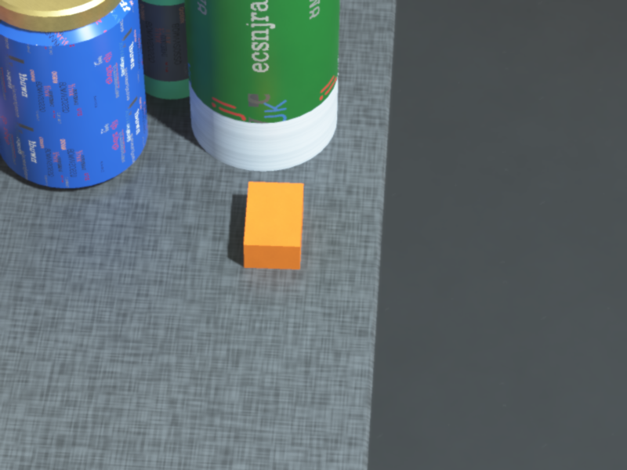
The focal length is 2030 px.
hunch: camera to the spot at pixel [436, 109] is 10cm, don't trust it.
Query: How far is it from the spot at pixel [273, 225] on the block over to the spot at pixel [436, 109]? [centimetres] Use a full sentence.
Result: The vector from the spot at pixel [273, 225] on the block to the spot at pixel [436, 109] has a length of 105.5cm.
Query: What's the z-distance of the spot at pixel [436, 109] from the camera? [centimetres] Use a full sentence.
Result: The depth of the spot at pixel [436, 109] is 217.4cm.
